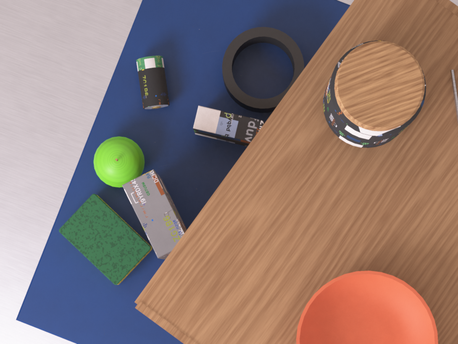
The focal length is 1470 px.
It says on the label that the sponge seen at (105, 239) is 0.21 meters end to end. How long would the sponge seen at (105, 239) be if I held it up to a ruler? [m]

Along its longest axis, the sponge seen at (105, 239) measures 0.21 meters.

